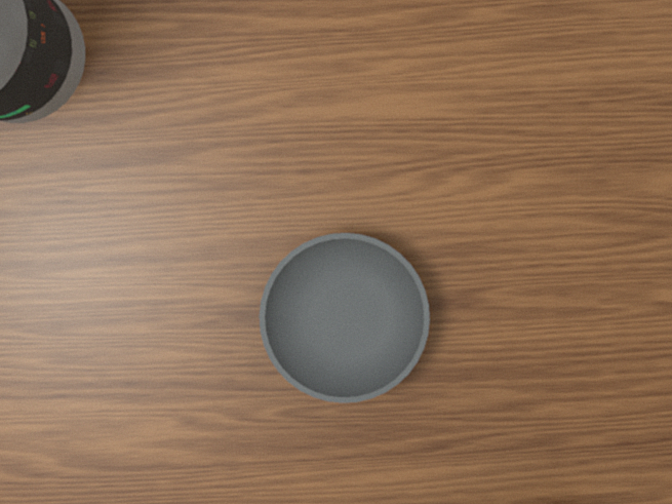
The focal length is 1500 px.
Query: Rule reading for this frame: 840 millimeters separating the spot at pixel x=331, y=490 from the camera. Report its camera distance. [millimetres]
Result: 840 millimeters
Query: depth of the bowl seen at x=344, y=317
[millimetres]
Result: ~831 millimeters
